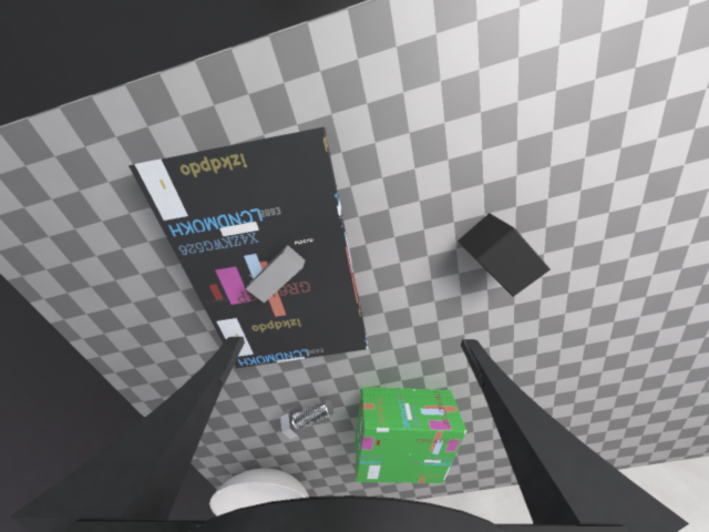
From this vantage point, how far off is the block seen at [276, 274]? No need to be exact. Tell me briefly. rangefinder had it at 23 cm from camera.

23 cm, as you mentioned.

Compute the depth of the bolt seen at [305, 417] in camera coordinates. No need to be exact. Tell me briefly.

The depth is 35 cm.

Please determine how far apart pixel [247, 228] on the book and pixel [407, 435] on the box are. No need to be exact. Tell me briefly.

I get 29 cm.

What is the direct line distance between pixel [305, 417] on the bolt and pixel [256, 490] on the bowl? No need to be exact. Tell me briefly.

I get 25 cm.

